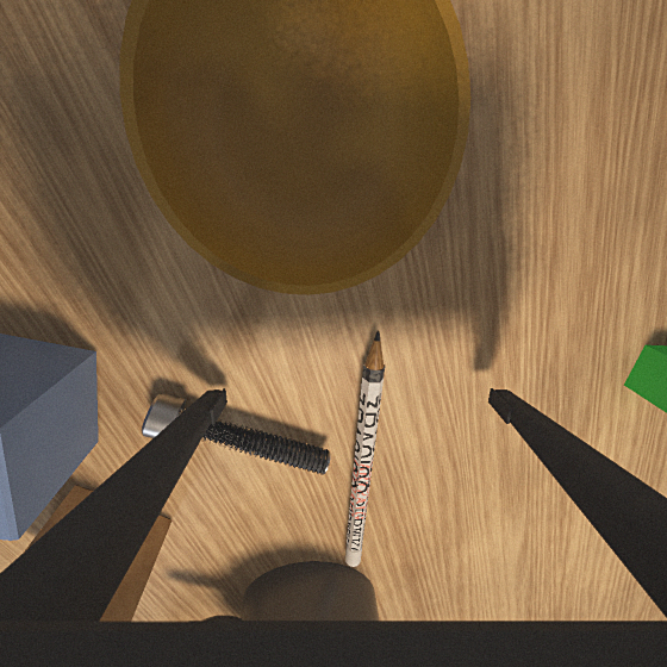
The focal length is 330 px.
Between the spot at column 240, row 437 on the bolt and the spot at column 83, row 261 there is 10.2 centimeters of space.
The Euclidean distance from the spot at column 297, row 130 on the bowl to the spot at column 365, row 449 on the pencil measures 15 centimeters.
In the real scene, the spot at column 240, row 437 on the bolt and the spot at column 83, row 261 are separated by 10.2 centimeters, point to point.
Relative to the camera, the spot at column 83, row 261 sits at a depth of 13.5 centimeters.
